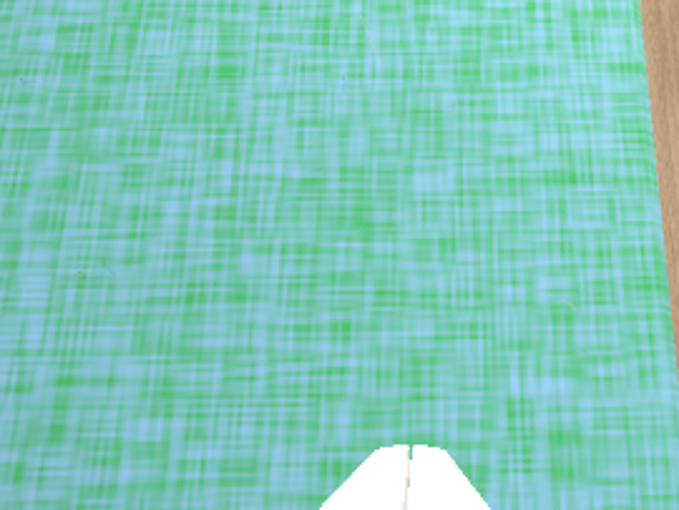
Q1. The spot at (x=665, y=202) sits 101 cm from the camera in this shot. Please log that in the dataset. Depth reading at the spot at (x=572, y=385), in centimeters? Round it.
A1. 20

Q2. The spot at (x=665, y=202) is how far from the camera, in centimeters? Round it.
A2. 101

